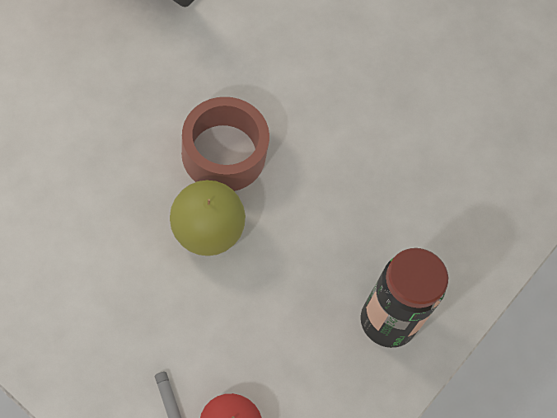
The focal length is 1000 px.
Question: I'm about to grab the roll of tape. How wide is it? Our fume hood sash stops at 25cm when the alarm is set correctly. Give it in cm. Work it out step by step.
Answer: Distance from the camera ≈ 113.7 cm
Opposite edges: (182, 133), (266, 150)
Size in pixels = sqrt((266 - 182)^2 + (150 - 133)^2) = 86 px
Physical size = distance from the camera * size in pixels / focal length = 113.7 * 86 / 1000 = 9.8 cm
